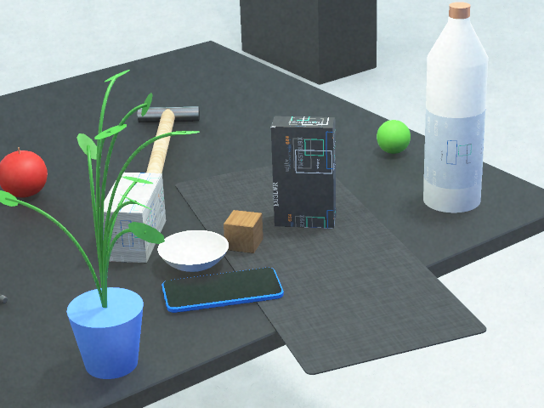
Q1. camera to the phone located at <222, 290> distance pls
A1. 5.2 ft

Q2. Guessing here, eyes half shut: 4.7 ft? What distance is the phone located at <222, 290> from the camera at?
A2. 5.2 ft

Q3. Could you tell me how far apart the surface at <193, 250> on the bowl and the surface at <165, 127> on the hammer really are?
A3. 1.4 ft

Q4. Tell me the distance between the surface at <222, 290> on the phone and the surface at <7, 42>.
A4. 11.2 ft

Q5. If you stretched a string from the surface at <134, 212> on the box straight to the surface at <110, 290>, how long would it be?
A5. 0.7 ft

